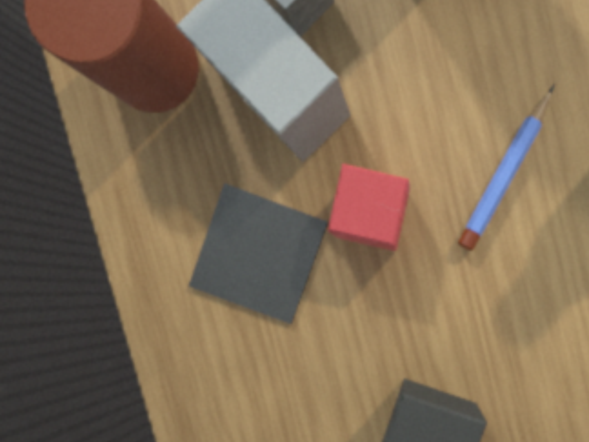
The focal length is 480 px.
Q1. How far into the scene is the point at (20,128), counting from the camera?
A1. Approximately 79.3 centimetres

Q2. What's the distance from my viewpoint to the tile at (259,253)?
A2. Approximately 27.9 centimetres

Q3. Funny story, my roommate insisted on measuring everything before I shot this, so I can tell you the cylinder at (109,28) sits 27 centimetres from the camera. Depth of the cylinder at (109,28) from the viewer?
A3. 27 centimetres

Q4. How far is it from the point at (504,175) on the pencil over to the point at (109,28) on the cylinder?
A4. Approximately 20.6 centimetres

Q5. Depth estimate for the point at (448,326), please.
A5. Approximately 26.9 centimetres

